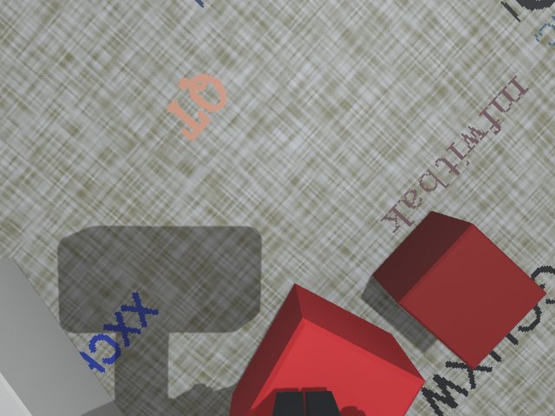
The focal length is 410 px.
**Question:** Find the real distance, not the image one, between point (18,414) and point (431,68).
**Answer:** About 6.8 inches.

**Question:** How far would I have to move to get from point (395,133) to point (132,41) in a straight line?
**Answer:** Estimated: 3.9 inches.

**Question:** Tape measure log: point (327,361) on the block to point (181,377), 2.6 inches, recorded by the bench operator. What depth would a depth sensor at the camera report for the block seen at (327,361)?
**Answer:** 4.7 inches.

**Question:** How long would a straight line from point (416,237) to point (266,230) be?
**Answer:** I get 2.1 inches.

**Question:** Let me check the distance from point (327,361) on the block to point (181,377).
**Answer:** 2.6 inches, going by the figure you gave.

